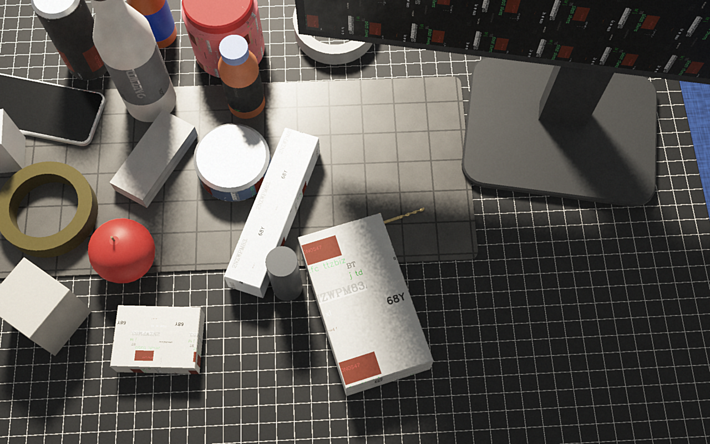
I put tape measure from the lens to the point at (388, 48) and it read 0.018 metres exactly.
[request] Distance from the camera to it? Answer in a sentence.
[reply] 0.018 metres can't be right. It looks like about 1.047 metres.
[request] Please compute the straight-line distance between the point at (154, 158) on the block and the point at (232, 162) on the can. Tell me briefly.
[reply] Roughly 0.091 metres.
